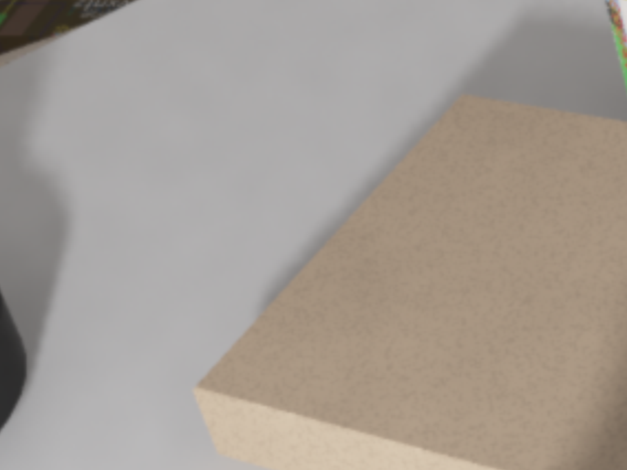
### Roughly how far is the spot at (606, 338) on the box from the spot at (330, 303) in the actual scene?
~10.4 cm

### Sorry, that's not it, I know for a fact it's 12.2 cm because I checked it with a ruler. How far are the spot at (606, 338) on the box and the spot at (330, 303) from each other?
12.2 cm

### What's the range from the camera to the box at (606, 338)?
~102 cm

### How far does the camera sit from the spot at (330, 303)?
~108.4 cm

